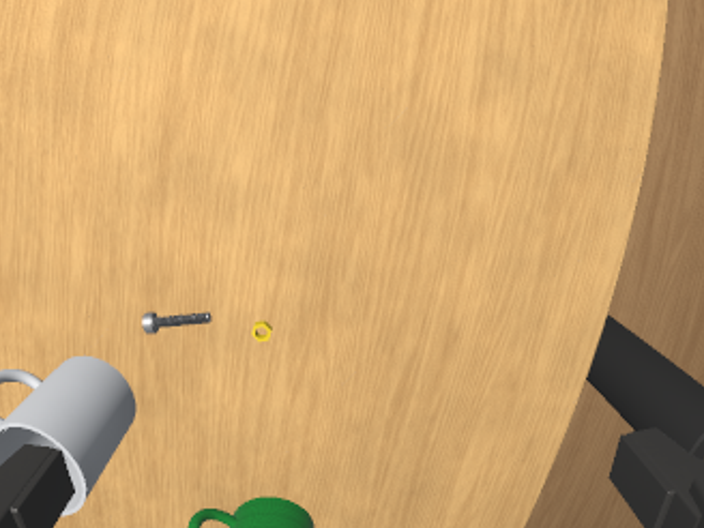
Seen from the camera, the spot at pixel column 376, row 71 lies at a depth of 12 inches.
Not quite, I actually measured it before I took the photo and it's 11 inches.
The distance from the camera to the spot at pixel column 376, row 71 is 11 inches.
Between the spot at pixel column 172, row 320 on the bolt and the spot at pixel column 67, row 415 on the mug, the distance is 3 inches.
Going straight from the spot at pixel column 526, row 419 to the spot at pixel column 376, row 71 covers 10 inches.
